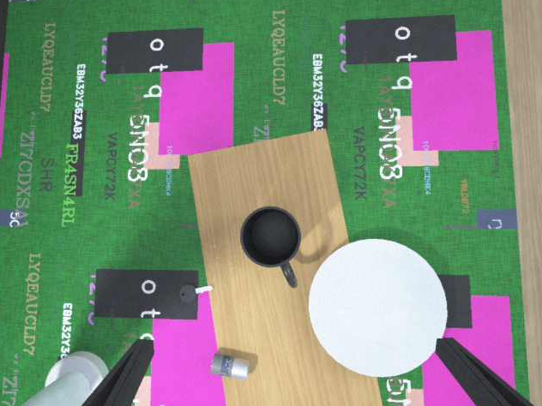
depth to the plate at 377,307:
472 mm.
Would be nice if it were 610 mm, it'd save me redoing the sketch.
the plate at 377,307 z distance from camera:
472 mm.
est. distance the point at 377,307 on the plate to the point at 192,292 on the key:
264 mm.
